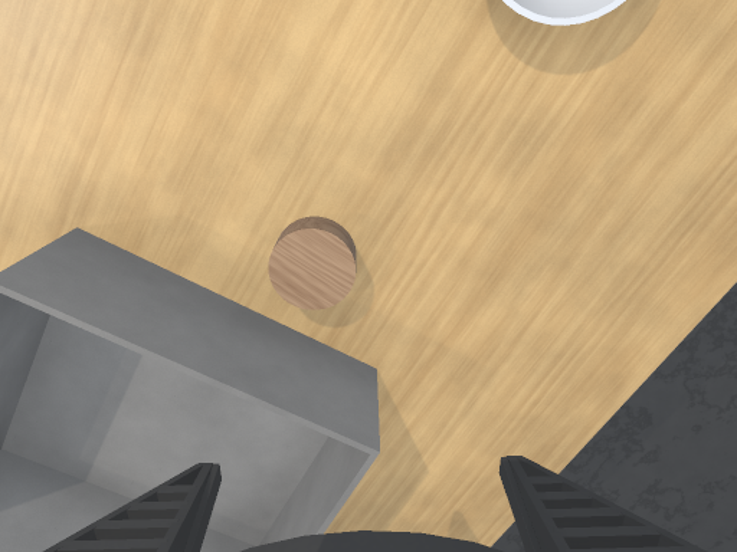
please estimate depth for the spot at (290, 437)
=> approximately 36 centimetres
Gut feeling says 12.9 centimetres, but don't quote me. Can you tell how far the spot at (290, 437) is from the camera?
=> approximately 36 centimetres
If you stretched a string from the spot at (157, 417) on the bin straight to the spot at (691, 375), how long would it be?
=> approximately 131.1 centimetres
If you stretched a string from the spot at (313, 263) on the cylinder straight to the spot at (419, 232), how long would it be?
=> approximately 6.5 centimetres
